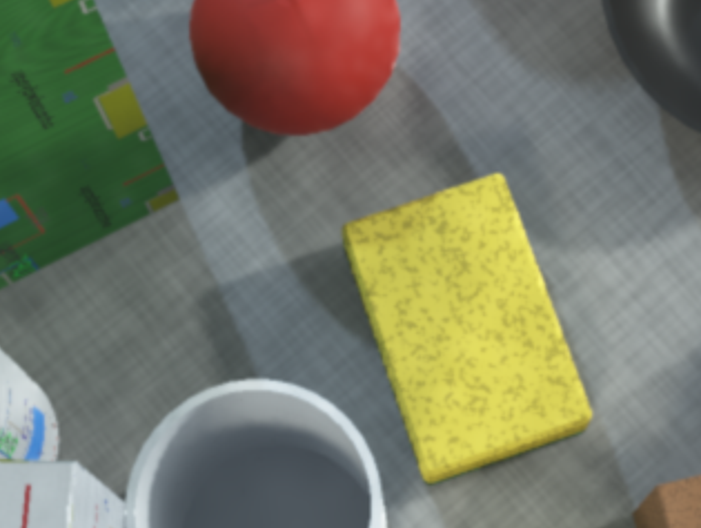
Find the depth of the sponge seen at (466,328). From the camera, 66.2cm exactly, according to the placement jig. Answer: 66.2cm.
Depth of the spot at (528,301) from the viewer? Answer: ~66.4cm.
